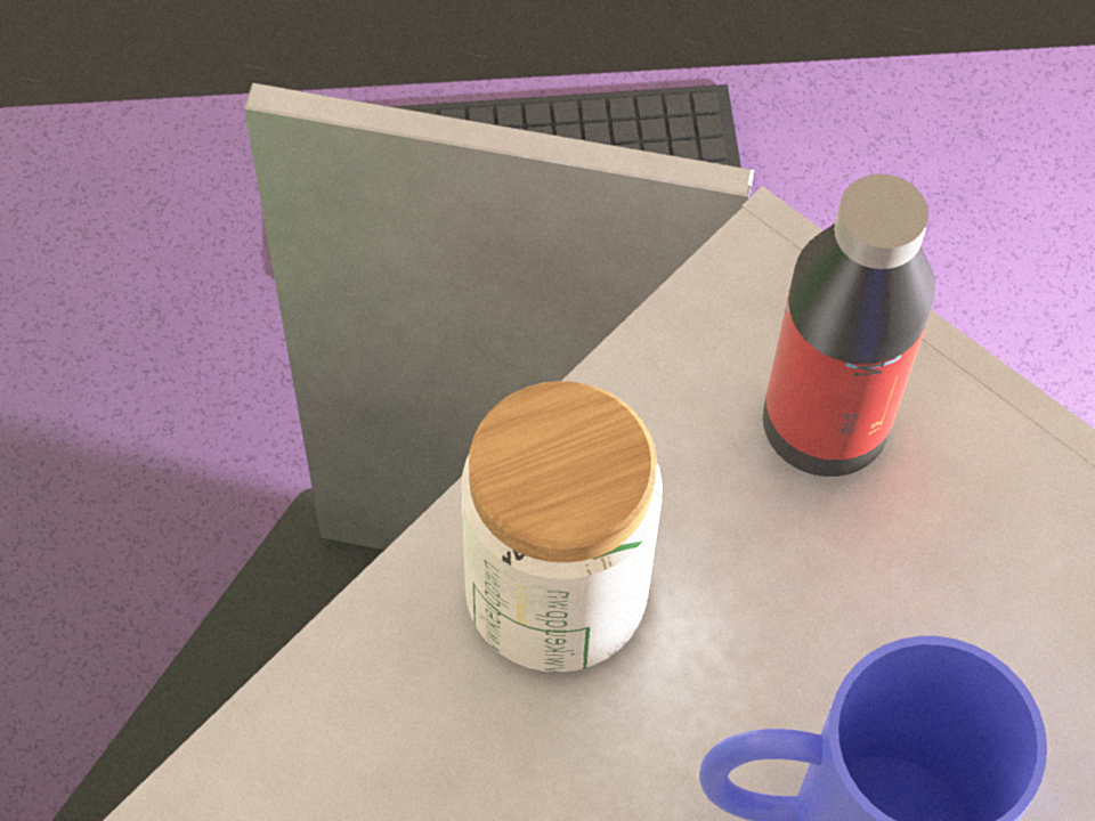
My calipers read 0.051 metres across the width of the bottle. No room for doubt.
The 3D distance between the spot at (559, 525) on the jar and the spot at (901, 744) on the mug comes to 0.165 metres.
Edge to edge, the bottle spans 0.051 metres.
